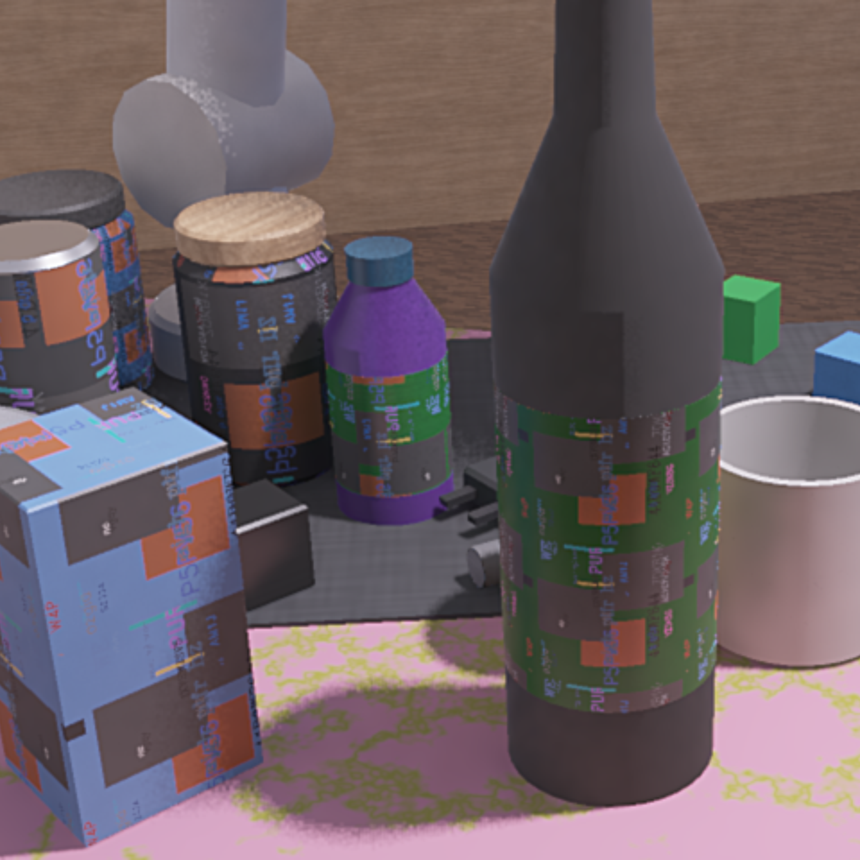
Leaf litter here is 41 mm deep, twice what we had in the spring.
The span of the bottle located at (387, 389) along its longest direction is 132 mm.
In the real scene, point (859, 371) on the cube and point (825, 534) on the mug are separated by 230 mm, point to point.
